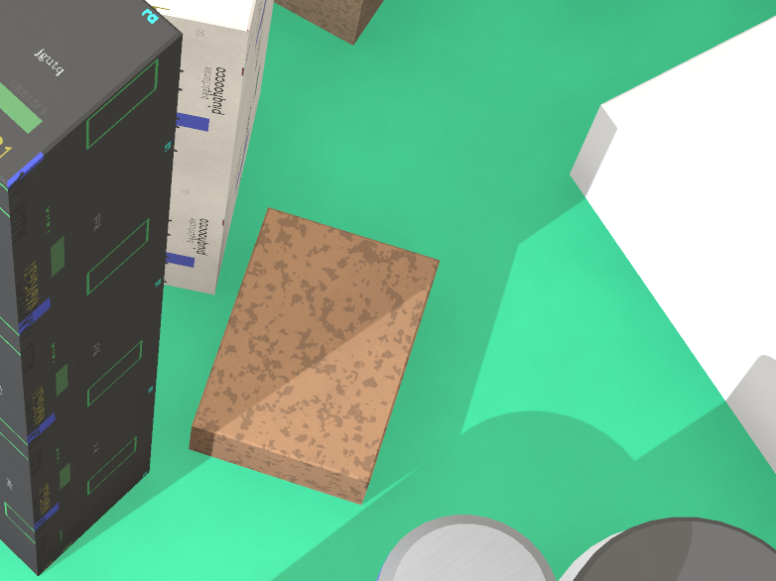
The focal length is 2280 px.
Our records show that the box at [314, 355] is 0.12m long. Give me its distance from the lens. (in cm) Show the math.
Actual span = 12.0 cm, as given
Edges: (273, 476), (350, 233)
Apparent span = sqrt((350 - 273)^2 + (476 - 233)^2) = 255 px
Depth = focal length * actual span / apparent span = 2280 * 12.0 / 255 = 107.3 cm
